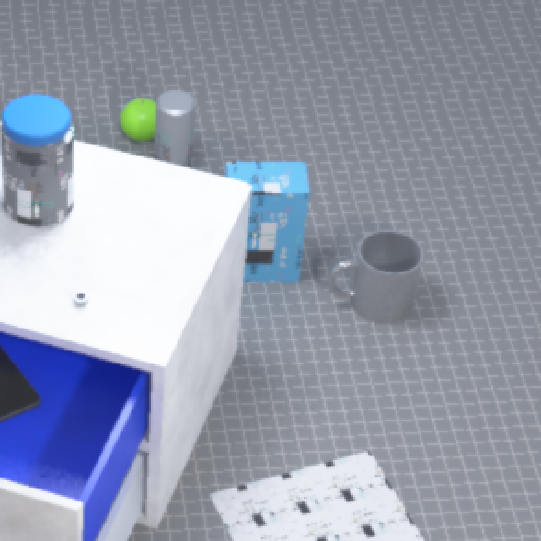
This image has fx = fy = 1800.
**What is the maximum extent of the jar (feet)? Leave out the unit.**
0.5

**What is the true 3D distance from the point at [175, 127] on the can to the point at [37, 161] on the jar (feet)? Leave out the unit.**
1.7

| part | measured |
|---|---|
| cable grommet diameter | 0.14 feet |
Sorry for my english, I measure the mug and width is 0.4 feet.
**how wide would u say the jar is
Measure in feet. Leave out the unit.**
0.3

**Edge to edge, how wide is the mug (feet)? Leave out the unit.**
0.4

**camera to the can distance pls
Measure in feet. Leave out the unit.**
8.4

